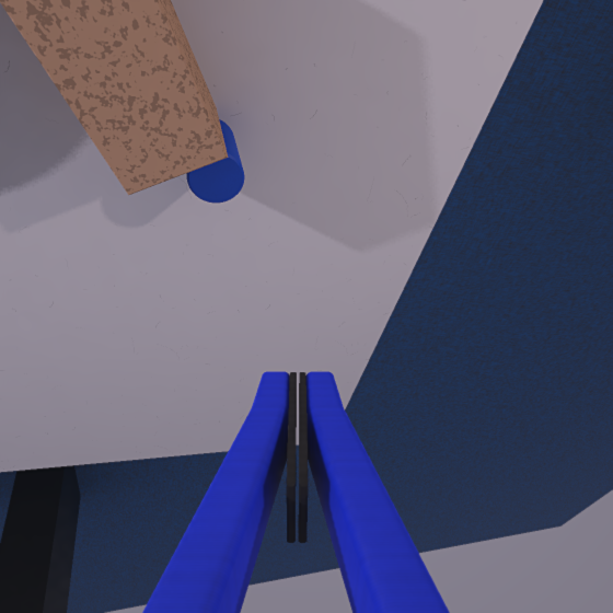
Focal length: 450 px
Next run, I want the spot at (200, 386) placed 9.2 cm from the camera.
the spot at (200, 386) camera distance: 44.3 cm.
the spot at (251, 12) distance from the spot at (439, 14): 10.8 cm.
